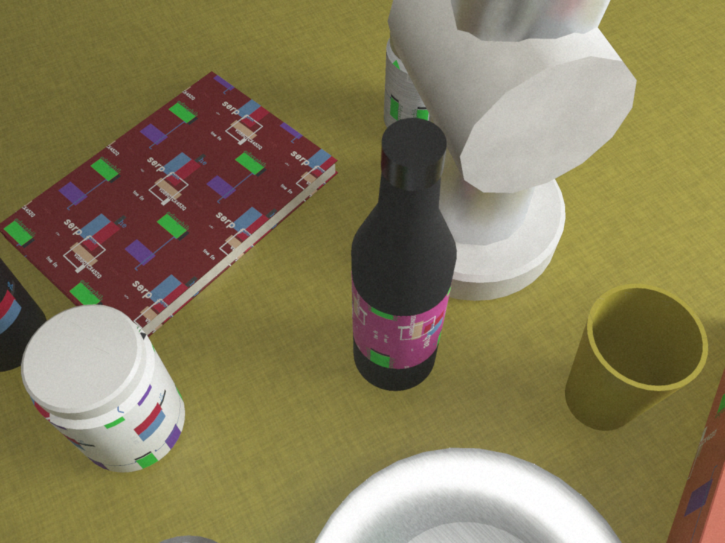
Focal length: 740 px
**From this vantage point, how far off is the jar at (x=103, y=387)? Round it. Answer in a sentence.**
Seen from the camera, the jar at (x=103, y=387) lies at a depth of 40 centimeters.

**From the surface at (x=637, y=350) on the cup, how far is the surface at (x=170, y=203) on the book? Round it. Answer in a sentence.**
As the crow flies, the surface at (x=637, y=350) on the cup to the surface at (x=170, y=203) on the book is 36 centimeters.

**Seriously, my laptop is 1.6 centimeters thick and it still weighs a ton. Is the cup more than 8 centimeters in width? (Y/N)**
N.

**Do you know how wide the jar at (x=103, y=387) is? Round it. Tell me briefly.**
In reality, the jar at (x=103, y=387) is 7 centimeters wide.

